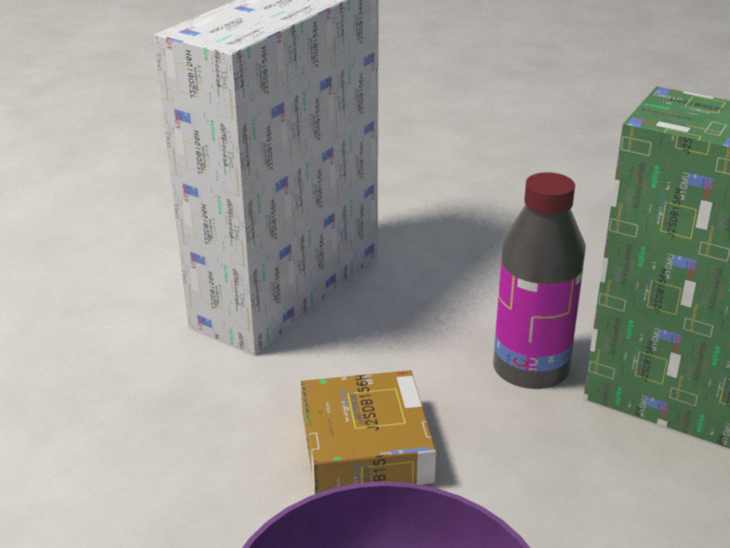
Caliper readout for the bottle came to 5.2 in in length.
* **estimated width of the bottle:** 1.8 in
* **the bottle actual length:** 5.2 in
